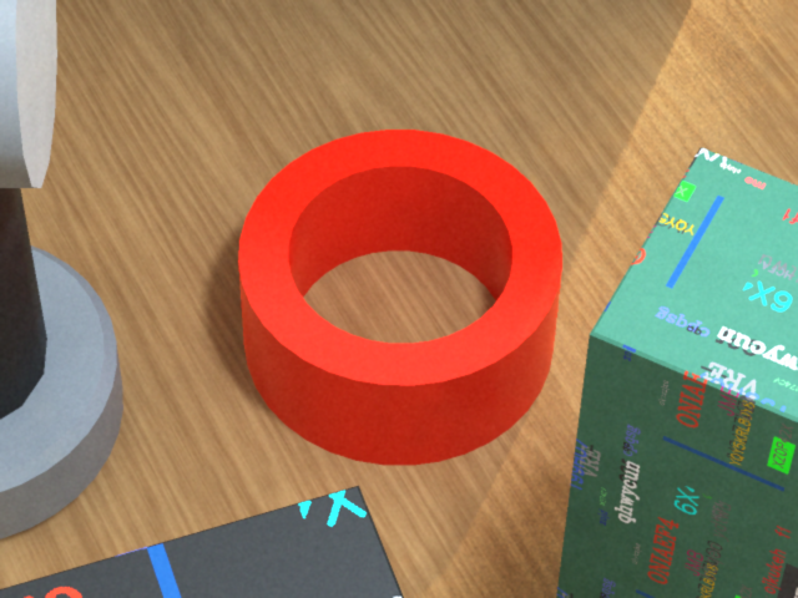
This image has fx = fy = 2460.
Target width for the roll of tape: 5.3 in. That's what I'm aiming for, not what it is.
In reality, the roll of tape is 4.2 in wide.
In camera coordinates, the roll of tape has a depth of 34.4 in.
